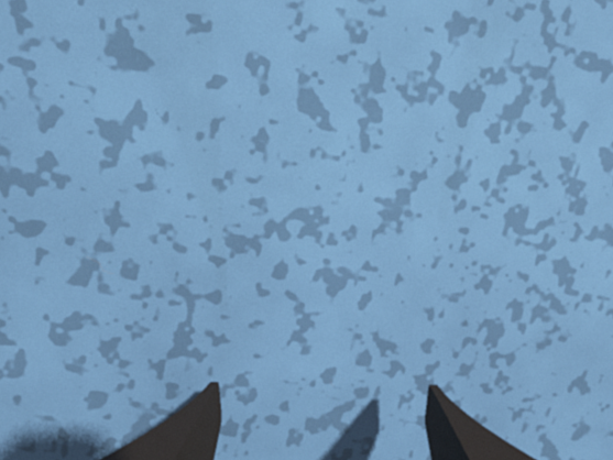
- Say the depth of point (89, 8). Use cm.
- 15 cm
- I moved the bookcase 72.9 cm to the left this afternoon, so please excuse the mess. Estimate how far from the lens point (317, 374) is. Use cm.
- 19.1 cm
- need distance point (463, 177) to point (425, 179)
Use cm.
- 1.7 cm
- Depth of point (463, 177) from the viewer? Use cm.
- 17.8 cm
